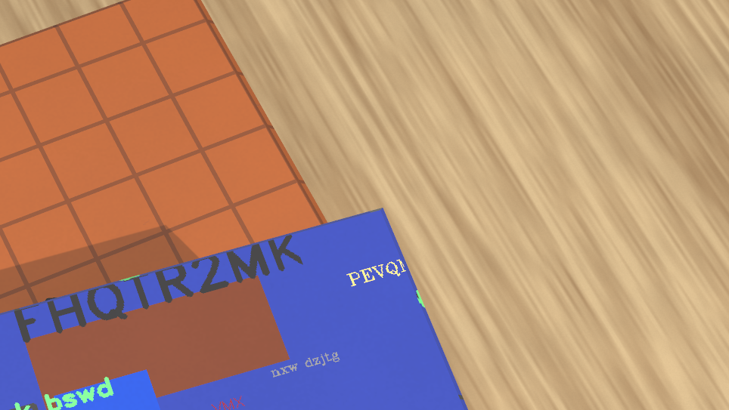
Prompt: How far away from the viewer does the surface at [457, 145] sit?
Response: 1286 mm

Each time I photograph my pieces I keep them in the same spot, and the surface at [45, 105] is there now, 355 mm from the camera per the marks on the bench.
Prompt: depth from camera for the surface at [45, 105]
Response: 355 mm

